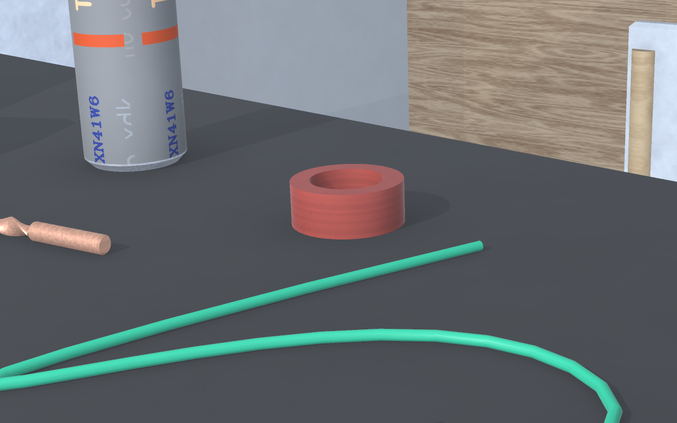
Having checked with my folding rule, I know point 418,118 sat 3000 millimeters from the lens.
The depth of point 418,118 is 3000 millimeters.
